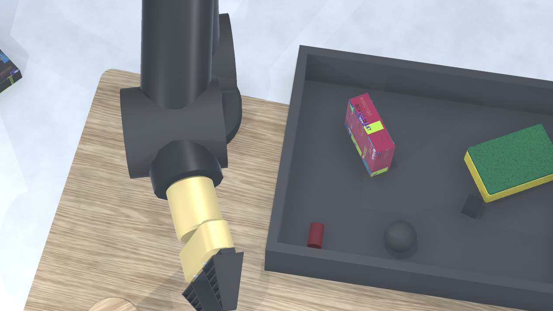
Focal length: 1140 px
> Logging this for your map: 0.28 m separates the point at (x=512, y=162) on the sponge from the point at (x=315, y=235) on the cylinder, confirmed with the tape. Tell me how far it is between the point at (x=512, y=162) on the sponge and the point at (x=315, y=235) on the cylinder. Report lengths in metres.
0.28 m.
